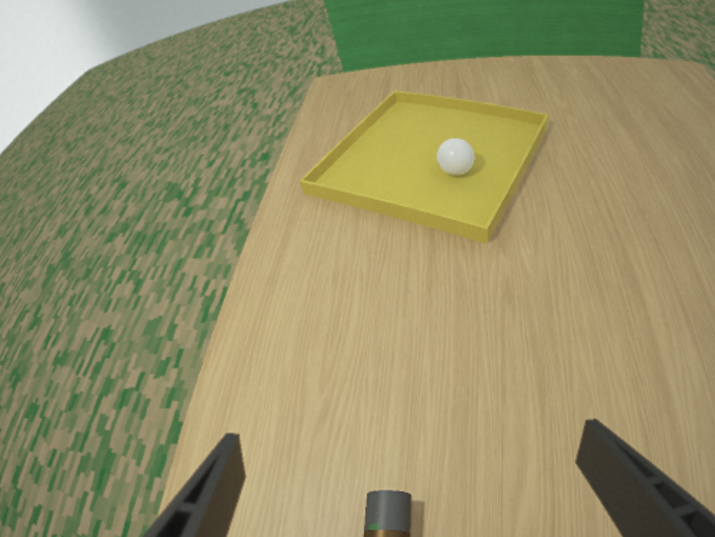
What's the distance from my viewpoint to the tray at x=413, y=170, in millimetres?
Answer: 443
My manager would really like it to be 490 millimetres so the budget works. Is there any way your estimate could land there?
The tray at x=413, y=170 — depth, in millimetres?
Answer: 443
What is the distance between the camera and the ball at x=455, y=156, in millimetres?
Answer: 398
